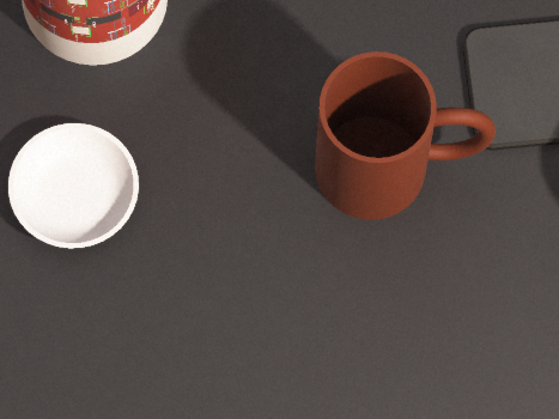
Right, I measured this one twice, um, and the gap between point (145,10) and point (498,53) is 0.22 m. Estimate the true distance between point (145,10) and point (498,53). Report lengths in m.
0.22 m.

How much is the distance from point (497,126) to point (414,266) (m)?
0.1 m.

